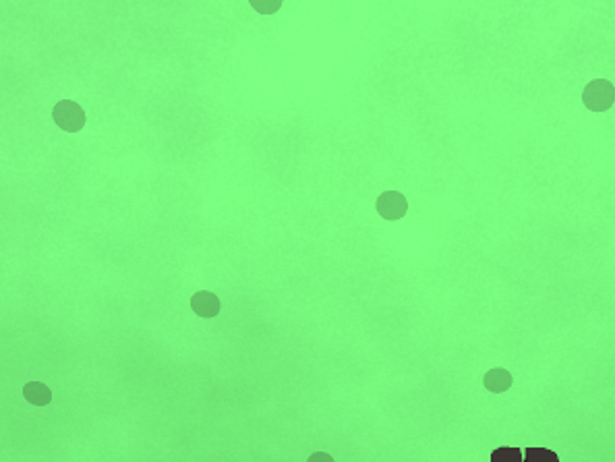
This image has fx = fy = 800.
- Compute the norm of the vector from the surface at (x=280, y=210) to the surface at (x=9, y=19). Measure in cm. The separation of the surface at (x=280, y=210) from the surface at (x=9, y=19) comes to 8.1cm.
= 8.1
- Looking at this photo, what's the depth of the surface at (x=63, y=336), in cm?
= 24.7
